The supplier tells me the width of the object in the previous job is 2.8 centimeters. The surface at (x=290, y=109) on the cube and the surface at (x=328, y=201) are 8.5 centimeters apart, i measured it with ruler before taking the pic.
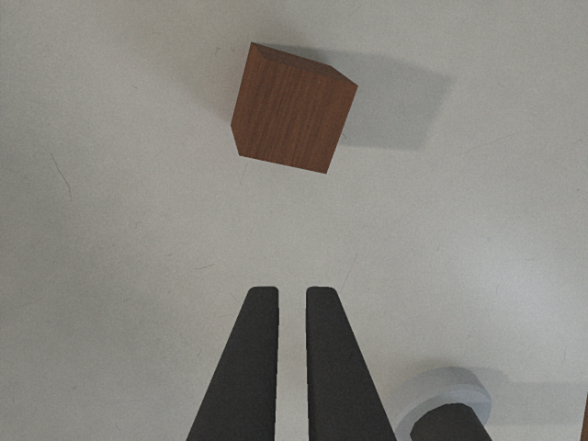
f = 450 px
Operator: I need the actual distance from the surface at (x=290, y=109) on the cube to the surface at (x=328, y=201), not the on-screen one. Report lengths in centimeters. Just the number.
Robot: 8.5
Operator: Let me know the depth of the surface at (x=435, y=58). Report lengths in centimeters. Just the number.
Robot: 22.9
